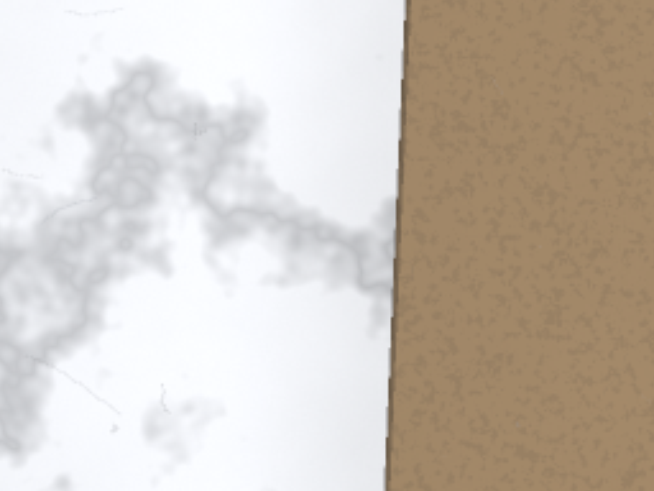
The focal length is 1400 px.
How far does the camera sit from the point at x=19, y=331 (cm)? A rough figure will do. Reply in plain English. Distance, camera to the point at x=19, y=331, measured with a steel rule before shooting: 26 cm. It's 26 cm, as stated.
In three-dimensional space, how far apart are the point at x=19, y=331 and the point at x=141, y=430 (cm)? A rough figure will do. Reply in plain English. It comes to 3 cm.
